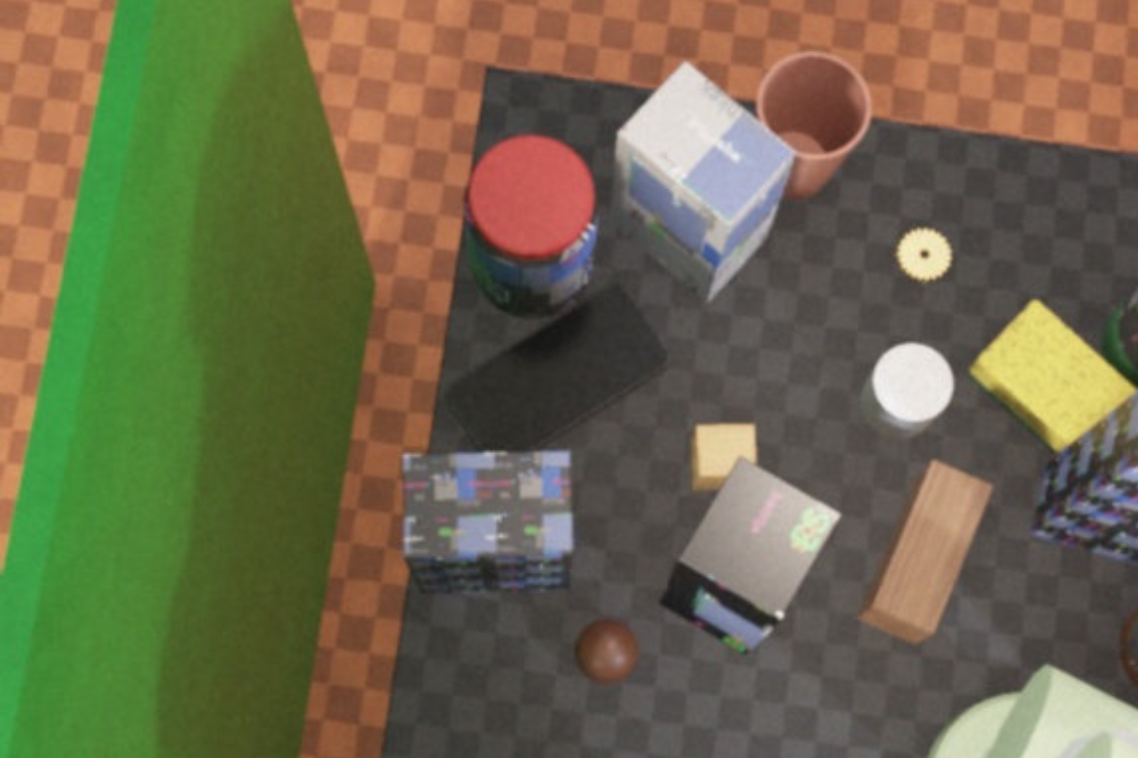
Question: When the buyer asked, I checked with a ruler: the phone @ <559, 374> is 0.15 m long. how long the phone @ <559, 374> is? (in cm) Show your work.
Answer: Physical size = 15.0 cm (as stated)
Answer: 15.0 cm
